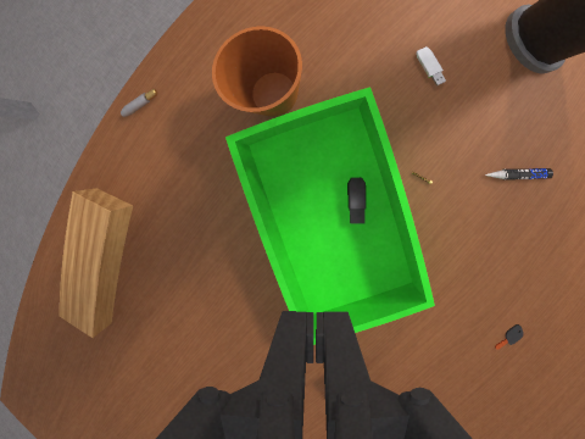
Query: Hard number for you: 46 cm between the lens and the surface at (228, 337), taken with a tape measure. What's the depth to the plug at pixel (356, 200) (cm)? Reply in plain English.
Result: 38.8 cm from the camera.
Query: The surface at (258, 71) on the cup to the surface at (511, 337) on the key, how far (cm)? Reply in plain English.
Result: It comes to 53.9 cm.
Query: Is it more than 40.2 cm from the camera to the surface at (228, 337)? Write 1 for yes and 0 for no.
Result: 1
